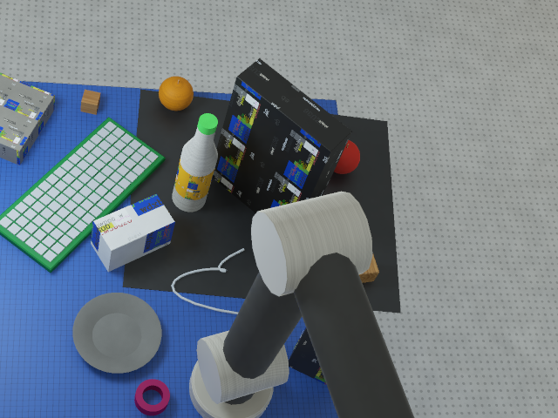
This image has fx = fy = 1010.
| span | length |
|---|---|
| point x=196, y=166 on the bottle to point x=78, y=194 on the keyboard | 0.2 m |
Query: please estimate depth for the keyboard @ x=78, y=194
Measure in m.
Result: Depth: 1.54 m.
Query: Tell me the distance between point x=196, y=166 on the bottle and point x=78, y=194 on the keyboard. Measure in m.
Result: Using the given value, 0.2 m.
